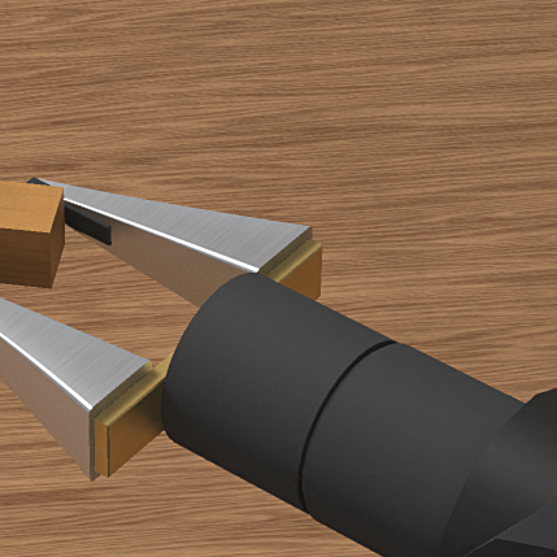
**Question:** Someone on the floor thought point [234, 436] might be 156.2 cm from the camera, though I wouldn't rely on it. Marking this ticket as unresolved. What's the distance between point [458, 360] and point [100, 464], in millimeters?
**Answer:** 1504 mm

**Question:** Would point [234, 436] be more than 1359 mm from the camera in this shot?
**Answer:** no

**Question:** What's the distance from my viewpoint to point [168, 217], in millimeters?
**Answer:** 1035 mm

